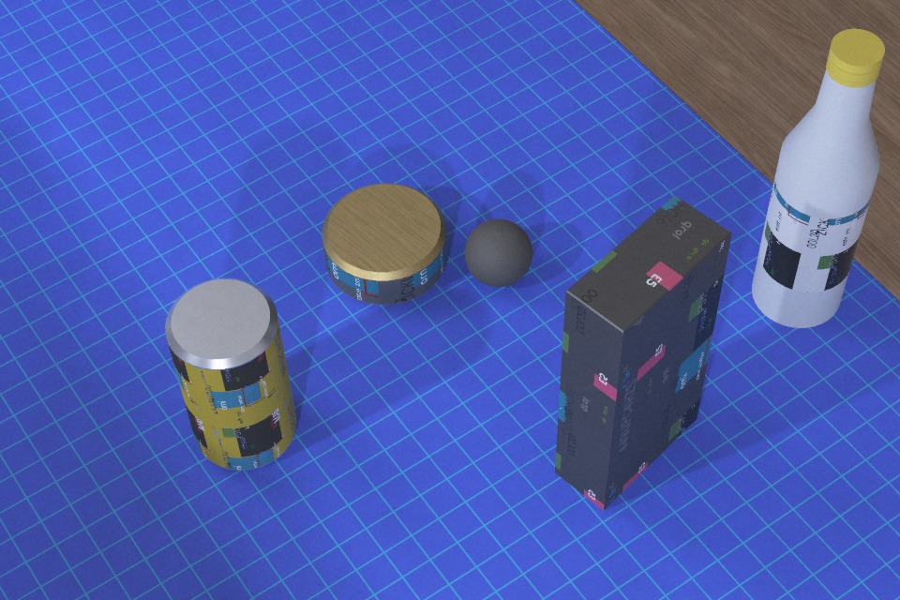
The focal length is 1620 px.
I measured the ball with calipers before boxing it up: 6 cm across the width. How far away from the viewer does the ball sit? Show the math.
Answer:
Real span = 6.0 cm, as given
Edges: (465, 253), (532, 253)
Apparent span = 532 − 465 = 67 px
Distance = focal length × real span ÷ apparent span = 1620 × 6.0 ÷ 67 = 145.1 cm
